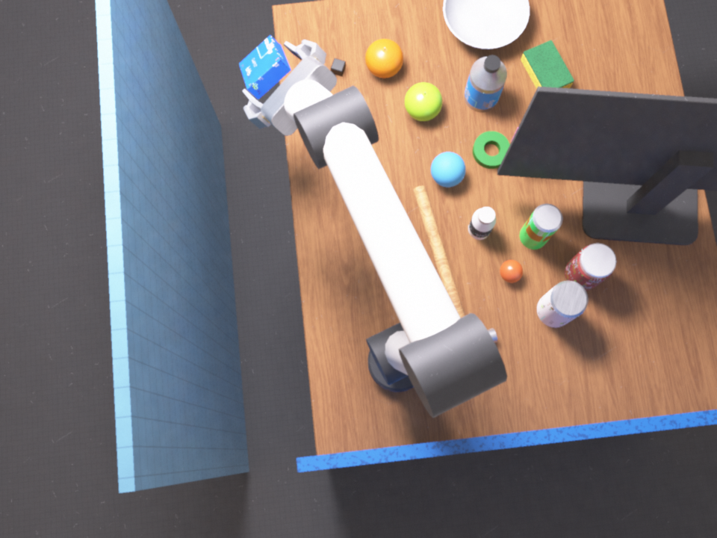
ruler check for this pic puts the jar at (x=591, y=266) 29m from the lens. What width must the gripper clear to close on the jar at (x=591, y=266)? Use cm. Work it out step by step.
29m can't be right, so I'll go by the picture.
Depth ≈ 145.3 cm
Edge pixels: (579, 252), (602, 281)
Apparent span = √((602 - 579)² + (281 - 252)²) = 37 px
Focal length ≈ 820 px
Physical span = depth × apparent span / focal length = 145.3 × 37 / 820 = 6.6 cm
